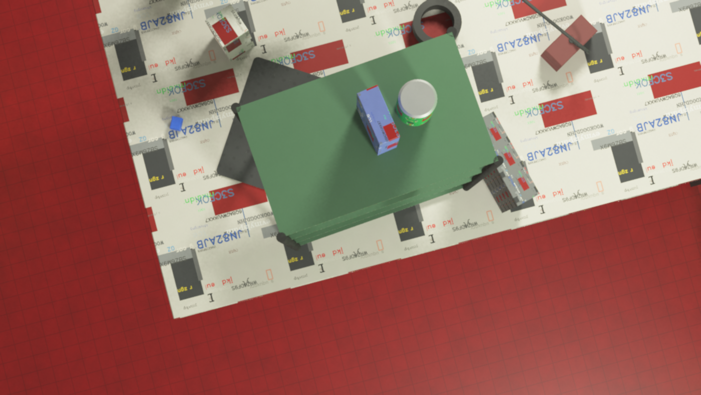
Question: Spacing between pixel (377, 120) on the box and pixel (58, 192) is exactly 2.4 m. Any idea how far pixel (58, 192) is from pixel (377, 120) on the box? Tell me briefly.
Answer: 2.4 m

